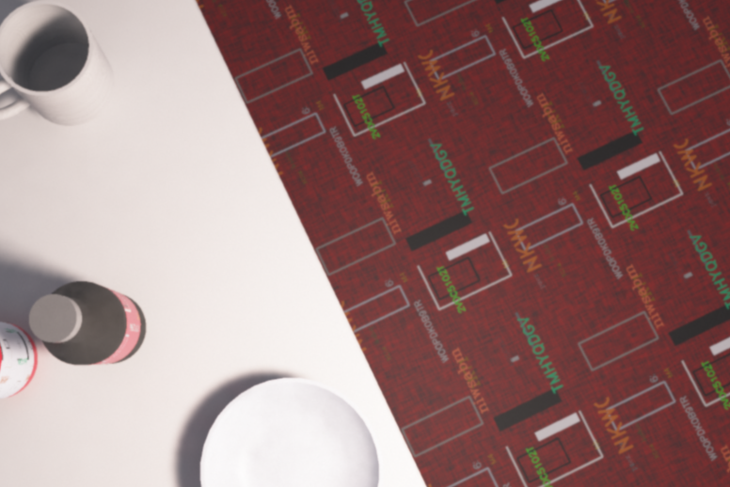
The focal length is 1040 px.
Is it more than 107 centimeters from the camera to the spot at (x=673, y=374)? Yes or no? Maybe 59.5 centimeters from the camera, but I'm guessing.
Yes.
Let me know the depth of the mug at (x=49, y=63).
~88.8 centimeters.
